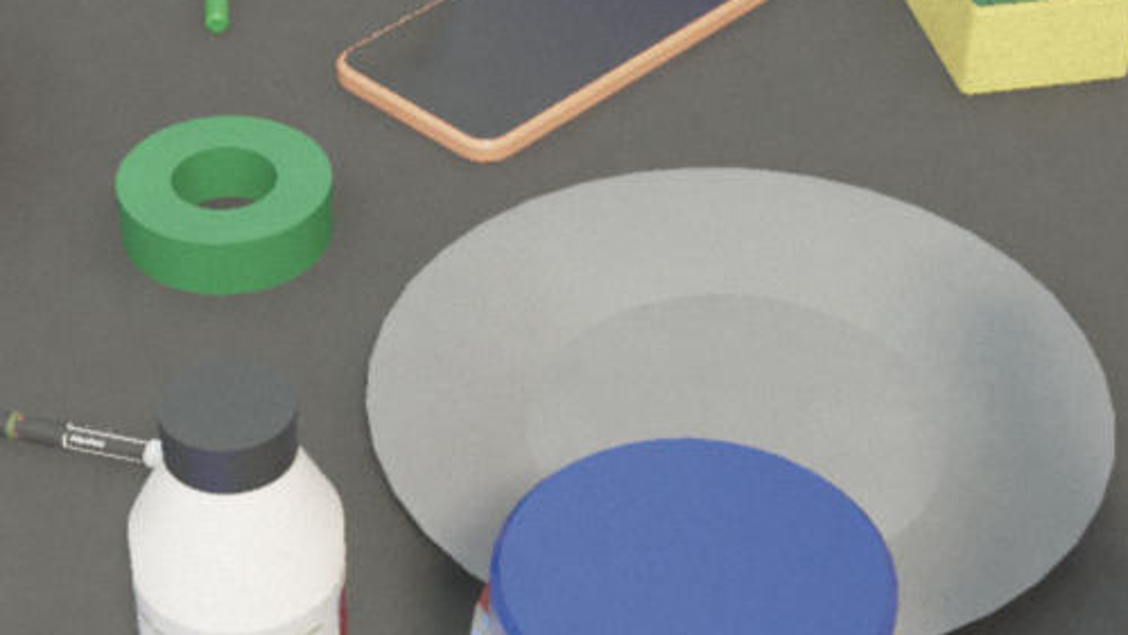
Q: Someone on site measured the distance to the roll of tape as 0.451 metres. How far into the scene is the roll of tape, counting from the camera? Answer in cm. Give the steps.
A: Distance from the camera ~ 45.1 cm (as stated)
There's nothing to calculate: the depth is 45.1 cm.
